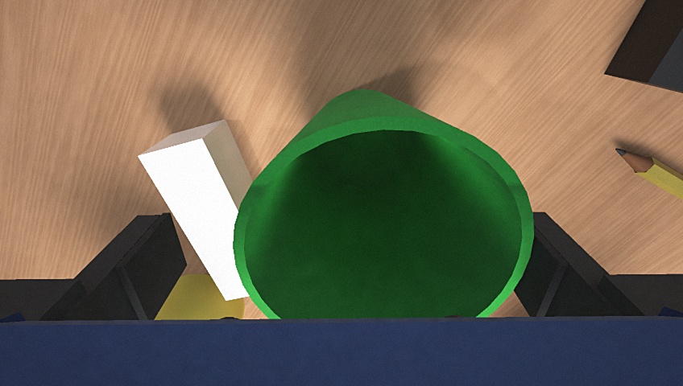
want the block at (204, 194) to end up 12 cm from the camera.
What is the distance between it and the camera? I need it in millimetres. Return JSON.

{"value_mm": 155}

